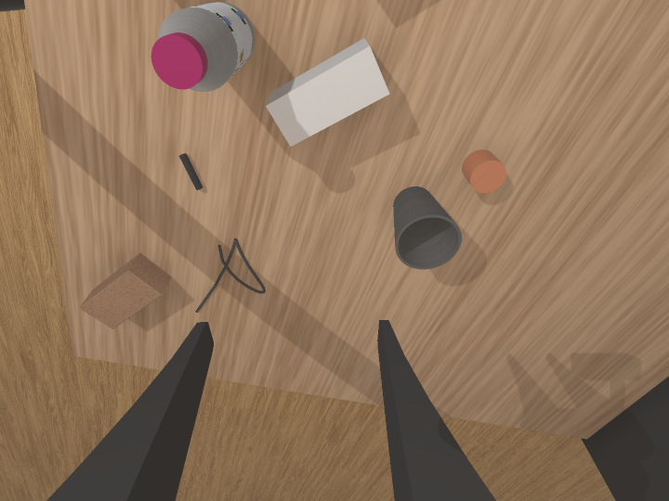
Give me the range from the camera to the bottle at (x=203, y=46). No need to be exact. about 24 cm
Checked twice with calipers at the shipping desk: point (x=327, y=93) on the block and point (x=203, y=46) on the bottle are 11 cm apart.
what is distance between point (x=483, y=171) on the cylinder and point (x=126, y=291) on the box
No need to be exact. about 43 cm
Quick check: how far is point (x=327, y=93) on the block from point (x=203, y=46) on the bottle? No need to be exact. 11 cm
